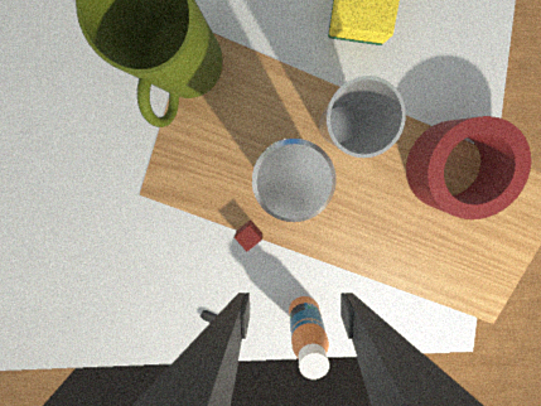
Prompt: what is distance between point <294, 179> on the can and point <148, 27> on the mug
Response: Looks like 22.6 centimetres.

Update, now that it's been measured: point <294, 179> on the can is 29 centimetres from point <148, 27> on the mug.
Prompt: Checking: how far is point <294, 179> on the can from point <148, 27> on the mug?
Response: Straight line: 29 centimetres.

